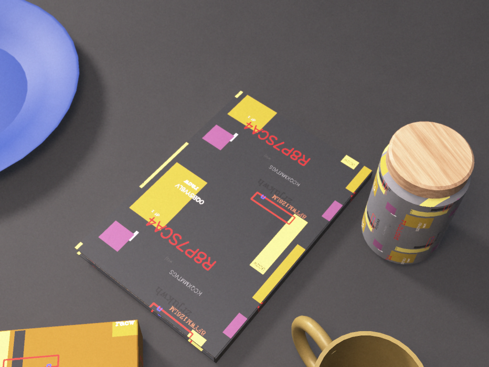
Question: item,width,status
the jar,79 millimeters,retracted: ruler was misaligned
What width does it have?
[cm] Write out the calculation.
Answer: Depth ≈ 51.8 cm
Endpoints: (377, 172), (455, 212)
Span in the image = √((455 − 377)² + (212 − 172)²) = 88 px
Focal length ≈ 690 px
Real span = depth × span in the image ÷ focal length = 51.8 × 88 ÷ 690 = 6.6 cm
